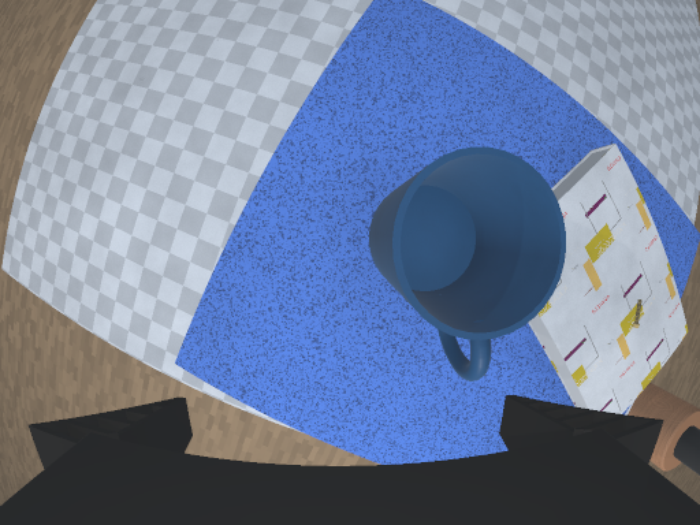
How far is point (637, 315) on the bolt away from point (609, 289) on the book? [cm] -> ~4.2 centimetres
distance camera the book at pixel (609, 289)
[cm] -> ~20.8 centimetres
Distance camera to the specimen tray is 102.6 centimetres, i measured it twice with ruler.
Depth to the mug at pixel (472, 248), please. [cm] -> ~23 centimetres
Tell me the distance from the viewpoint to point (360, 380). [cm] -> ~24 centimetres
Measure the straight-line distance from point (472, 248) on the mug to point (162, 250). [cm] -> ~22.1 centimetres
